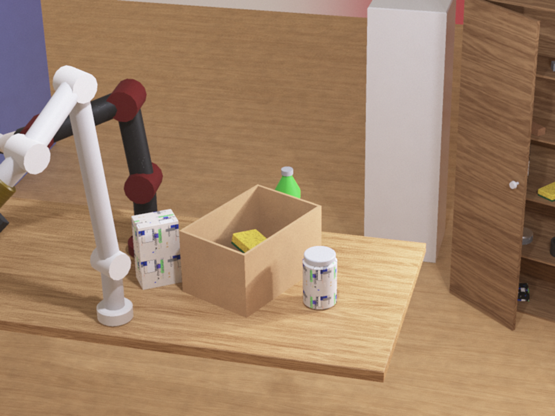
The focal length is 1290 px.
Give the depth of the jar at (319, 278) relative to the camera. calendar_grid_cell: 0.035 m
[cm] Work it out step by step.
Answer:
Physical size ≈ 14.9 cm
Edge pixels: (319, 246), (319, 309)
Size in the image = 309 - 246 = 63 px
Depth = focal length · physical size / size in the image = 1290 · 14.9 / 63 = 305.1 cm
